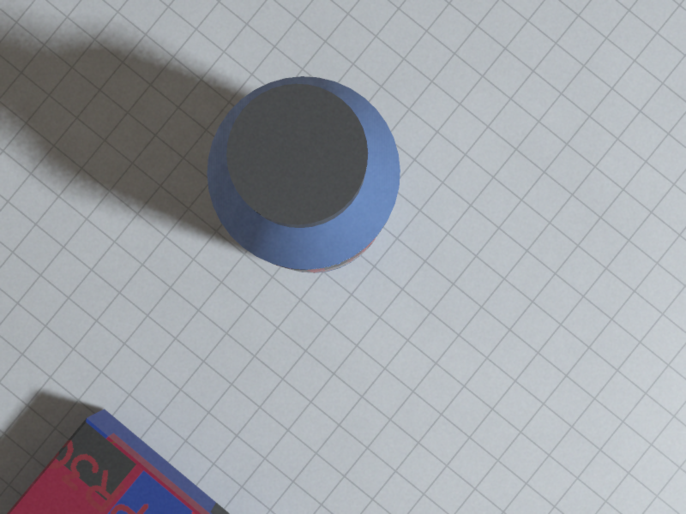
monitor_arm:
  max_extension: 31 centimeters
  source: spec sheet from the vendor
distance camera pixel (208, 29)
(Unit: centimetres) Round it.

35 centimeters

